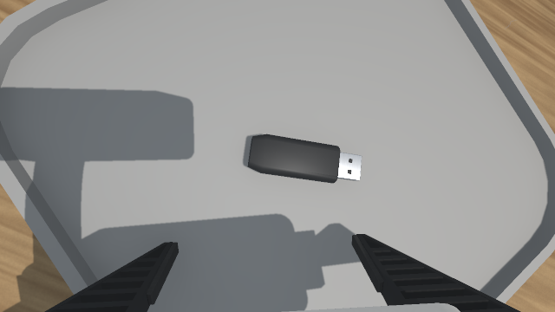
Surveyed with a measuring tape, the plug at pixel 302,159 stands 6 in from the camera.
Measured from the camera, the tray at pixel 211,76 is 6 in away.
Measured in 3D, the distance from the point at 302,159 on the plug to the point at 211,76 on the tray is 3 in.
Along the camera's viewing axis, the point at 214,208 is 6 in out.
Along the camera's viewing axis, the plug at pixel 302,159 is 6 in out.
